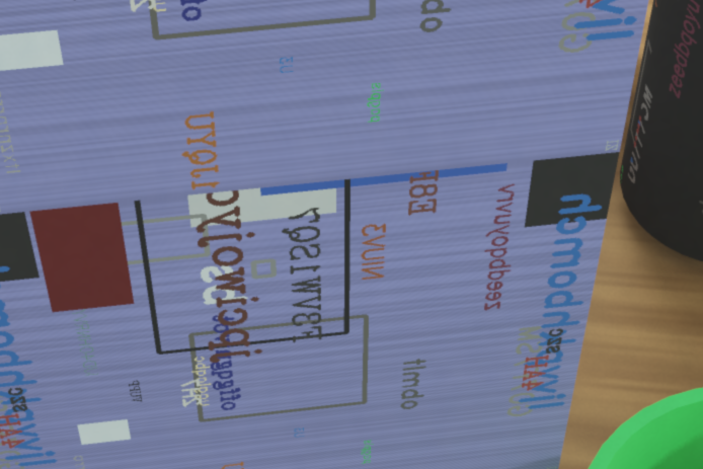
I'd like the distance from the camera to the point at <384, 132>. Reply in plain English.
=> Measured from the camera, the point at <384, 132> is 24.8 centimeters away.
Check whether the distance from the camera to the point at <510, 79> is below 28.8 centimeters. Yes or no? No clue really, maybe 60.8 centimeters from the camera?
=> Yes.
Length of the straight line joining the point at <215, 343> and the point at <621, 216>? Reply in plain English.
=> From the point at <215, 343> to the point at <621, 216> it is 23.9 centimeters.
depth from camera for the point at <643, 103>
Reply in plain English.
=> The point at <643, 103> has a depth from the camera of 46.3 centimeters.
